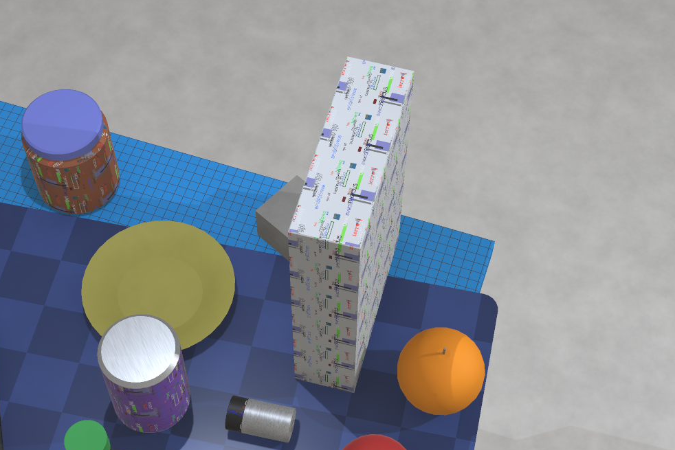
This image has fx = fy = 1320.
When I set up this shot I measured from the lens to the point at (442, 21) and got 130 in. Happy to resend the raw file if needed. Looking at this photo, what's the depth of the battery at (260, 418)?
That's 62.6 in.
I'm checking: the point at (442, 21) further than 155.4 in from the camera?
No.
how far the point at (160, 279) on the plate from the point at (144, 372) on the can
9.5 in
